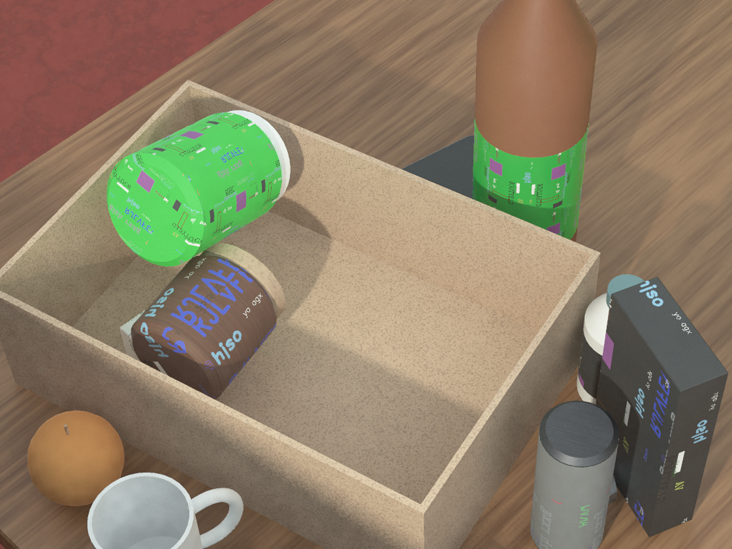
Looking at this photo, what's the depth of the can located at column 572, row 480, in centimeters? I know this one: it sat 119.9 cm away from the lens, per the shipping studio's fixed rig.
119.9 cm
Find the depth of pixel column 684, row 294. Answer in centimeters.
148.6 cm
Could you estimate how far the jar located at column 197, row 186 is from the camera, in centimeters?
130.8 cm
